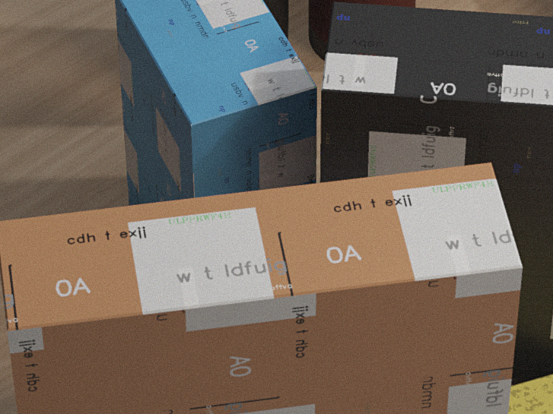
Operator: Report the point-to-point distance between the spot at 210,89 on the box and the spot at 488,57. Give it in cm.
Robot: 13.9
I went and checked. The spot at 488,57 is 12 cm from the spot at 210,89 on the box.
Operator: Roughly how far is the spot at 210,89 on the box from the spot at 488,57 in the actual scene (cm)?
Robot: 12
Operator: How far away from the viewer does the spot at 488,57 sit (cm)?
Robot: 103.2
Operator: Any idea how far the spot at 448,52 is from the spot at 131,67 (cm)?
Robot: 16.2
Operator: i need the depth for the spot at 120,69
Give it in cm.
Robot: 114.9
